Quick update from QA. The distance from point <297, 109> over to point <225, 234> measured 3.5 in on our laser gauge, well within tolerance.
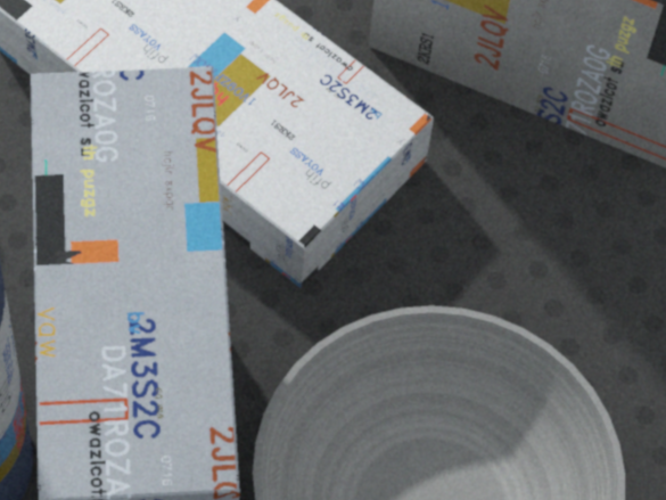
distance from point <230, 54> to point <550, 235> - 8.9 in.
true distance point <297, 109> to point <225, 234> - 3.5 in.
